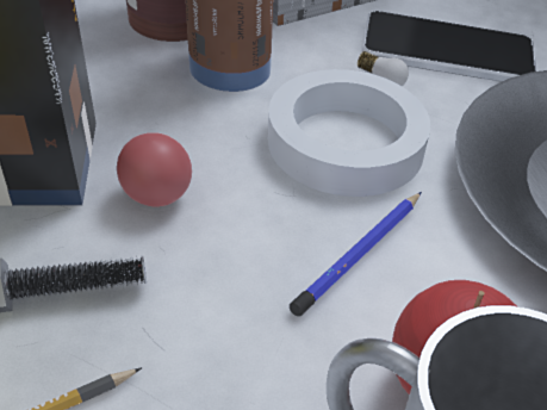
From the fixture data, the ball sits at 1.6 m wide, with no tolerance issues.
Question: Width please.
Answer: It looks closer to 1.6 inches, so I'd double-check that 1.6 m.

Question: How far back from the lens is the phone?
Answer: It's roughly 23.5 inches from the lens.

